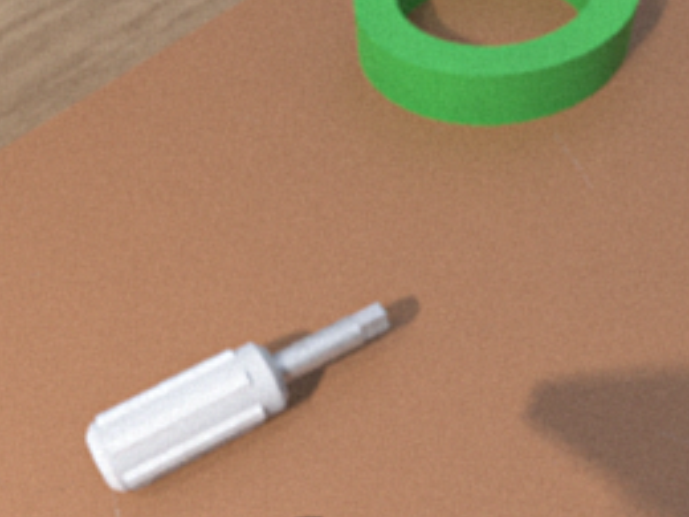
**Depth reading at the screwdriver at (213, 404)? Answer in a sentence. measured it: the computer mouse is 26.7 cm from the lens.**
The camera is 25.4 cm from the screwdriver at (213, 404).

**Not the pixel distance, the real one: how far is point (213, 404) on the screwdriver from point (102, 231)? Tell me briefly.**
Around 11 cm.

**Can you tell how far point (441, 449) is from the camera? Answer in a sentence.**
The camera is 26.5 cm from point (441, 449).

